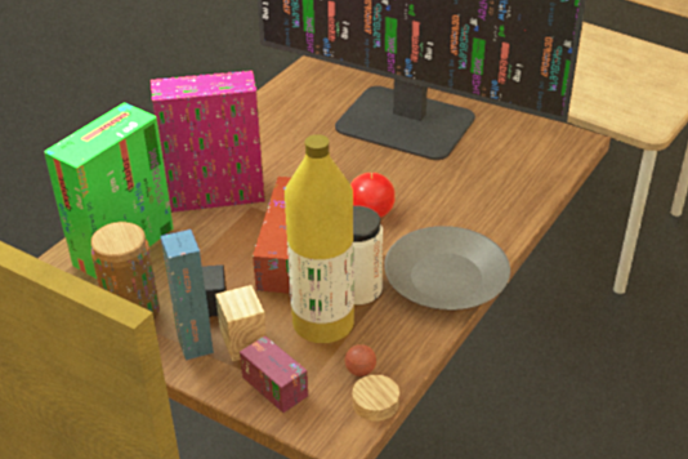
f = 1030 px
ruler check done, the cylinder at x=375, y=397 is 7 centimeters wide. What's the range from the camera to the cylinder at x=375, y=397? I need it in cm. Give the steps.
True span ≈ 7.0 cm (from the question)
Endpoints: (352, 397), (398, 397)
Span in pixels = 398 - 352 = 46 px
Depth = focal length · true span / span in pixels = 1030 · 7.0 / 46 = 156.7 cm
